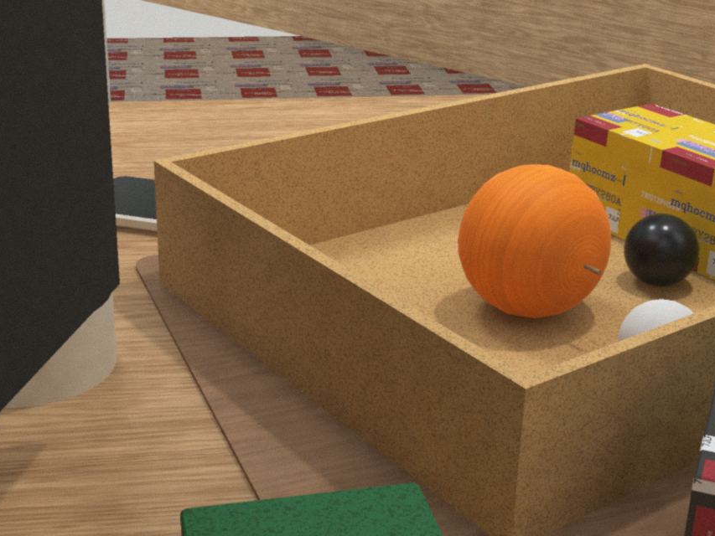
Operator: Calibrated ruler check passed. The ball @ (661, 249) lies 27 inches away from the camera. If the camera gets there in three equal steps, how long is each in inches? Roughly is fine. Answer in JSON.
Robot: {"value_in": 9}
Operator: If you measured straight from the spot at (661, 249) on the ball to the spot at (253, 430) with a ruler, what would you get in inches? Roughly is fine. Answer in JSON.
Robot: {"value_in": 10}
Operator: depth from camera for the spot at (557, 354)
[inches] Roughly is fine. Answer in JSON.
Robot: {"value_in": 25}
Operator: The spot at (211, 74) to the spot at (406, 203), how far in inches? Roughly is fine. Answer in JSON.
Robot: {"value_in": 152}
